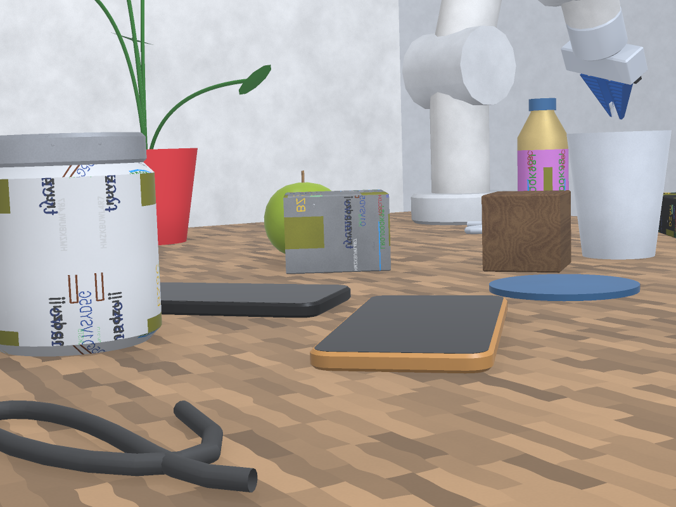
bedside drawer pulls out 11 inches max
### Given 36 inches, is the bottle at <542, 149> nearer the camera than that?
no

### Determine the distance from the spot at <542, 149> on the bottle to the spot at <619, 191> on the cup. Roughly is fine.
13 inches

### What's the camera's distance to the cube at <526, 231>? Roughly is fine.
Somewhere near 28 inches.

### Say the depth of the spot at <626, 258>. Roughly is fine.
Around 30 inches.

